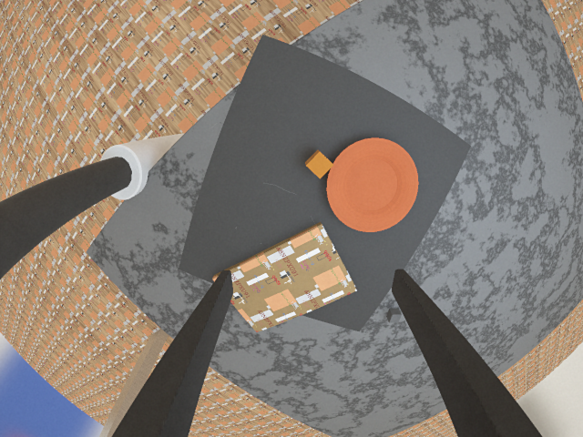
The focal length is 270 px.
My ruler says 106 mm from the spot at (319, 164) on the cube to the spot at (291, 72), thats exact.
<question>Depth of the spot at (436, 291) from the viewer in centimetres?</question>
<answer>35.9 cm</answer>
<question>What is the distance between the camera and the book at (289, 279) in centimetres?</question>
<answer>33.4 cm</answer>
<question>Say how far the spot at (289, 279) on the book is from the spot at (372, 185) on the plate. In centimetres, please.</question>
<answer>15.5 cm</answer>
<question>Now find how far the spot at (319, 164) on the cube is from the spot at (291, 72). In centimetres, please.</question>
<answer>10.6 cm</answer>
